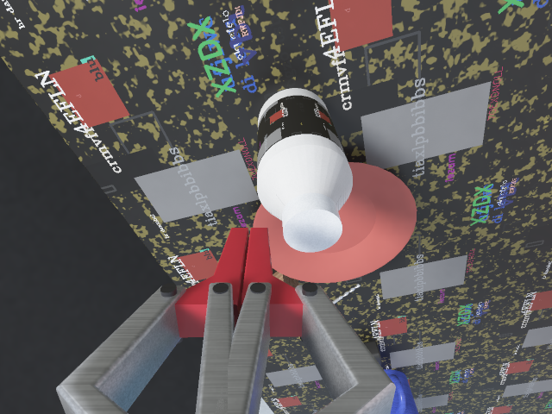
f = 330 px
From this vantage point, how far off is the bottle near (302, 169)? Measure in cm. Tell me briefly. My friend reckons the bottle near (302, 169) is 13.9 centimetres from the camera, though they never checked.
Estimated at 17.4 centimetres.
